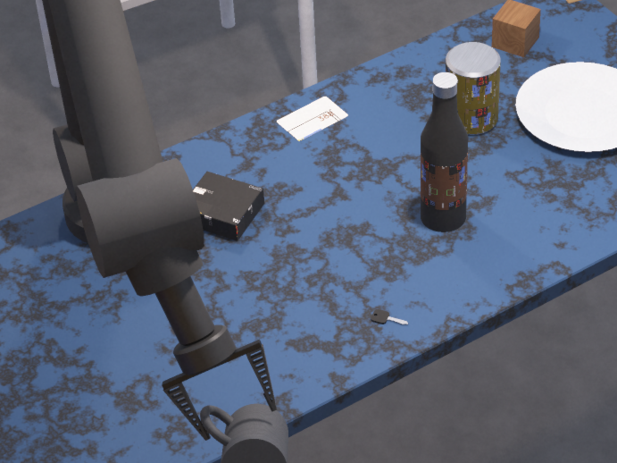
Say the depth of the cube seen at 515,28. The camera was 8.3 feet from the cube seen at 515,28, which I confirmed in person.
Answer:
8.3 feet
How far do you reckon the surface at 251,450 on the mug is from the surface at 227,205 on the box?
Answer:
1.9 feet
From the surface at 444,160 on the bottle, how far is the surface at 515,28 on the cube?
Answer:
1.3 feet
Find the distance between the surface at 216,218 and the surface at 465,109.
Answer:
1.2 feet
